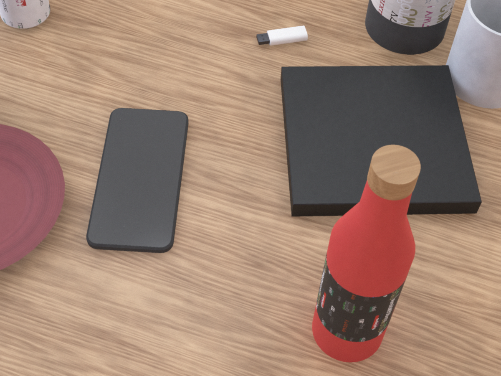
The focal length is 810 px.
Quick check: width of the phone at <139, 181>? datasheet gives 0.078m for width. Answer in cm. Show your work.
True span = 7.8 cm (given)
Answer: 7.8 cm
